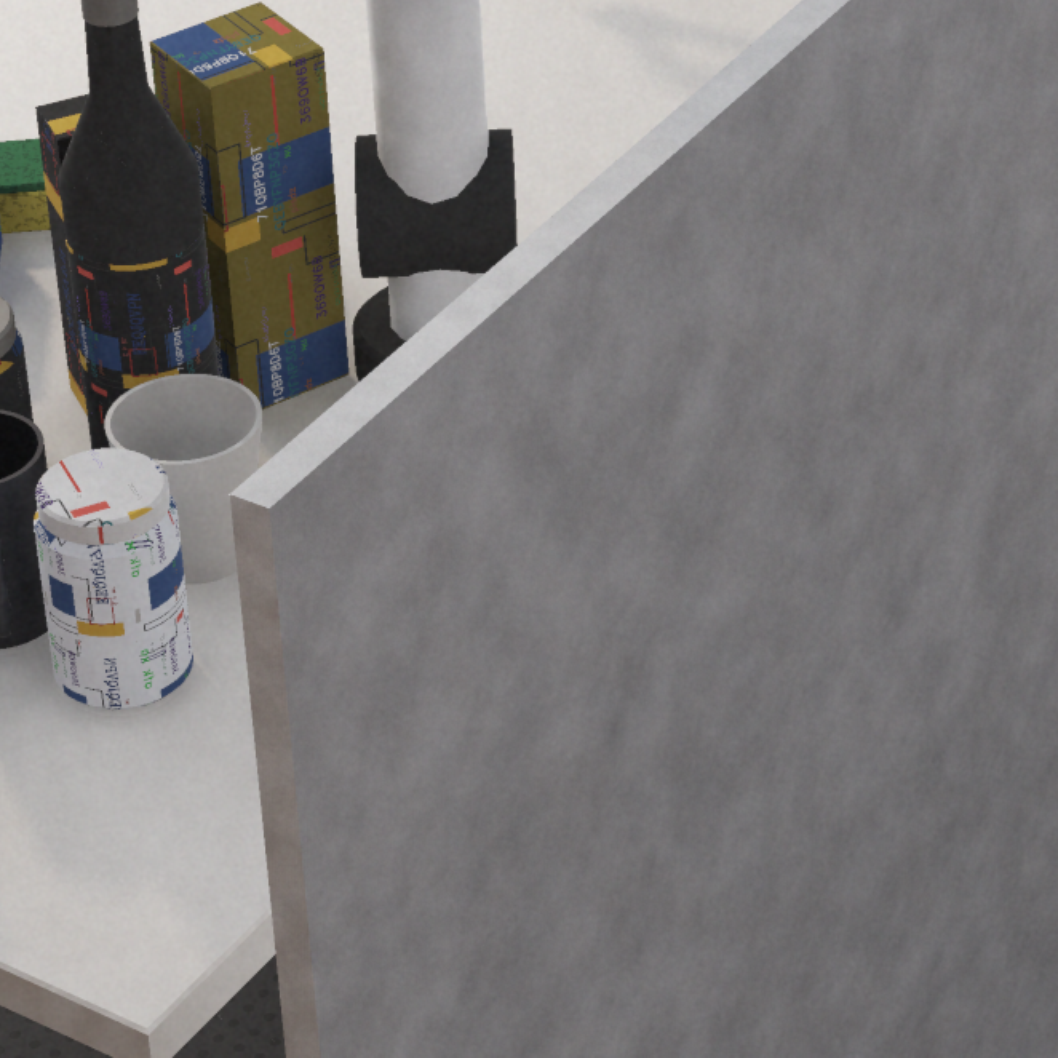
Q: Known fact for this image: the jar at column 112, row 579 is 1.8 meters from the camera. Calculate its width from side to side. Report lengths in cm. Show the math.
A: Depth: about 180.0 cm (as stated)
Endpoints: (41, 588), (182, 570)
Apparent size = sqrt((182 - 41)^2 + (588 - 570)^2) = 142 px
Focal length: about 4060 px
Real size = depth * apparent size / focal length = 180.0 * 142 / 4060 = 6.3 cm
